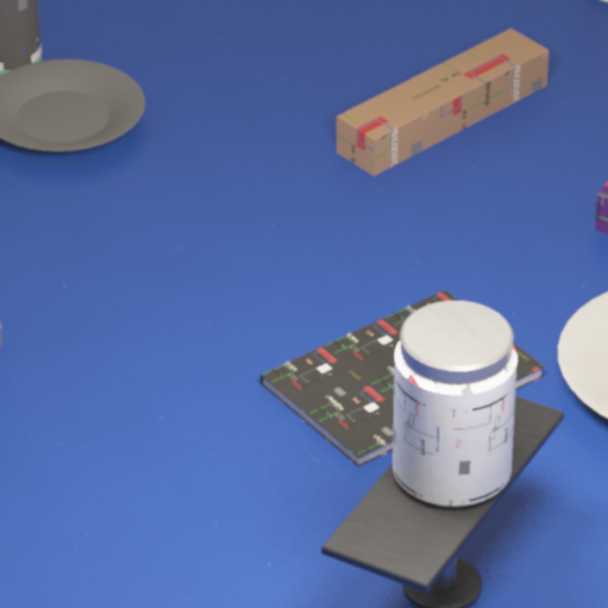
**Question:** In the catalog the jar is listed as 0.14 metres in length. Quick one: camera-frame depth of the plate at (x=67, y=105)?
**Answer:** The camera is 2.78 metres from the plate at (x=67, y=105).

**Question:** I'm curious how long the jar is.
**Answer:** I'll go with the given 0.14 metres.

